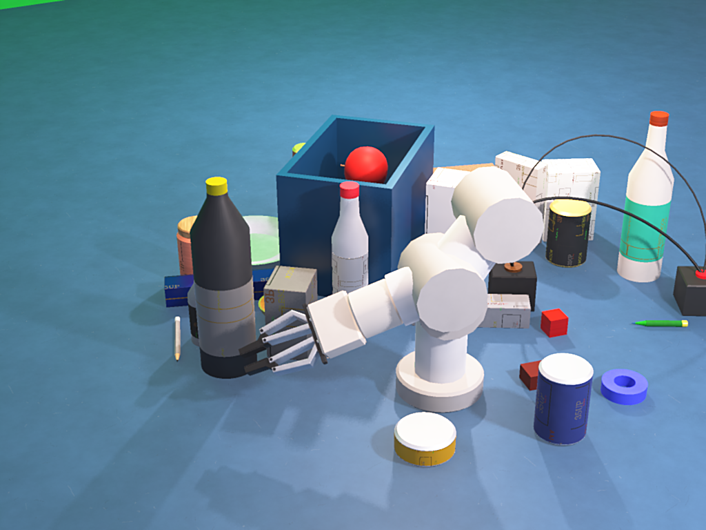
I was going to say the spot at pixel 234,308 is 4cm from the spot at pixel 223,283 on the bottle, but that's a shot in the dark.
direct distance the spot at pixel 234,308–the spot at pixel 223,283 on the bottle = 5cm.
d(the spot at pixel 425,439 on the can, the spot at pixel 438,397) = 11cm.
